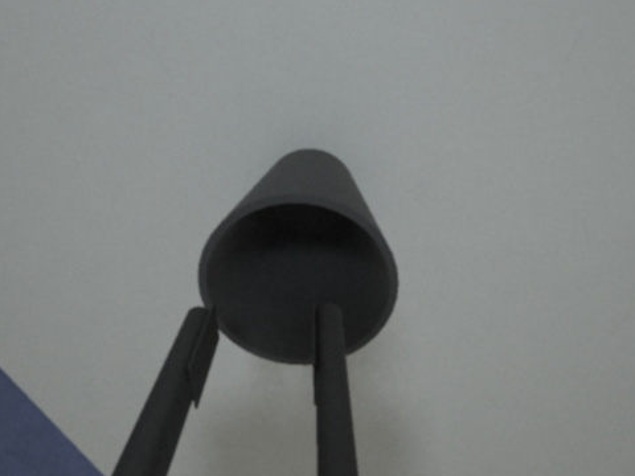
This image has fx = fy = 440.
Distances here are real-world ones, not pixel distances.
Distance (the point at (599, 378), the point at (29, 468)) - 166 cm
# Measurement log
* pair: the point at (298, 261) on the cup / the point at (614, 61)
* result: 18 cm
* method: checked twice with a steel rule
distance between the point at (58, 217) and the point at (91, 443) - 19 cm
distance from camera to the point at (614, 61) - 21 cm
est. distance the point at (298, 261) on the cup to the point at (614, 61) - 18 cm
